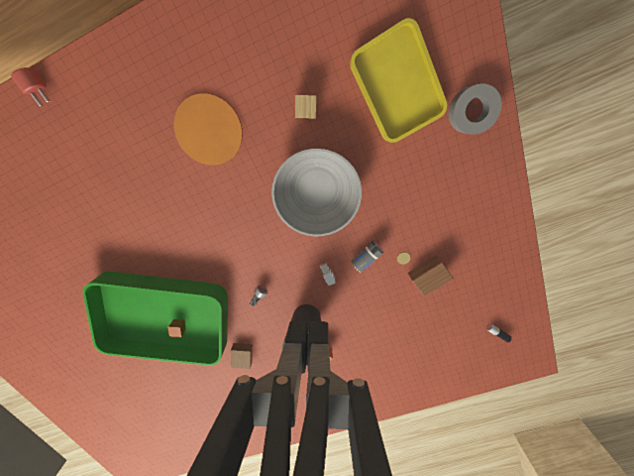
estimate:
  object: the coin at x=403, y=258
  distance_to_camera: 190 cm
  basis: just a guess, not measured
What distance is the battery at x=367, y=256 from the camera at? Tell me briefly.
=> Around 48.6 cm.
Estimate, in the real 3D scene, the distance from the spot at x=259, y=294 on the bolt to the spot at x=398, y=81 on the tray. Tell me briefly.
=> Roughly 38.5 cm.
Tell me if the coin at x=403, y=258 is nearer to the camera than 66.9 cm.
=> yes
